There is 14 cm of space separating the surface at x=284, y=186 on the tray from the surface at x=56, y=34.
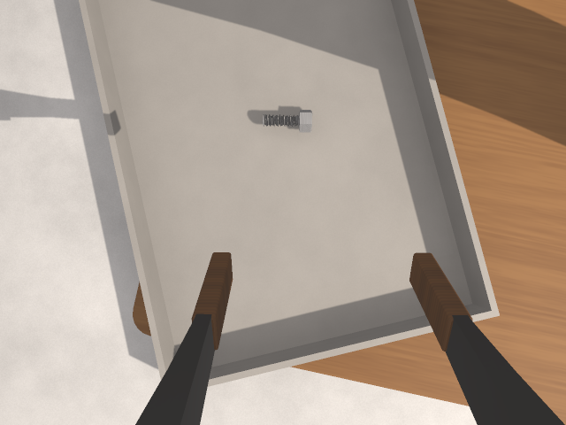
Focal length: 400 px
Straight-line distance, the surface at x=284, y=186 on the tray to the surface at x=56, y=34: 14 cm.
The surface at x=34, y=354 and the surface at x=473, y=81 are 25.3 cm apart.
